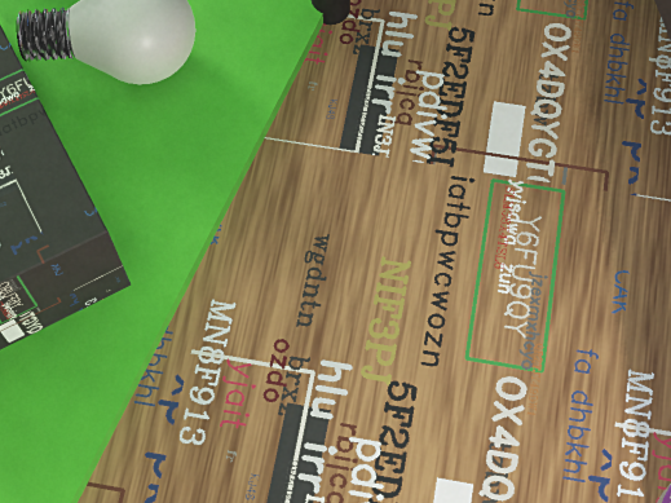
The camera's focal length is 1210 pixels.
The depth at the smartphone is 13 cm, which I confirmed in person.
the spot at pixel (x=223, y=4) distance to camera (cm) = 63.6
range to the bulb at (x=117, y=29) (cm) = 57.2
